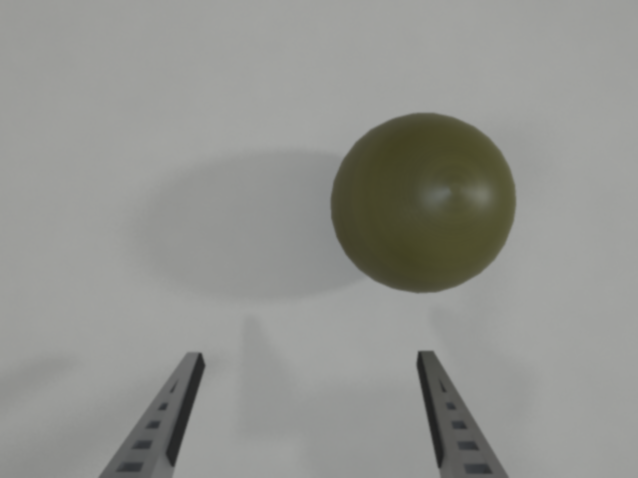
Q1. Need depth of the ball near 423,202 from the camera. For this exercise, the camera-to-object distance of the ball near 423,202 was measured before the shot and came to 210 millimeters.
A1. 210 millimeters.

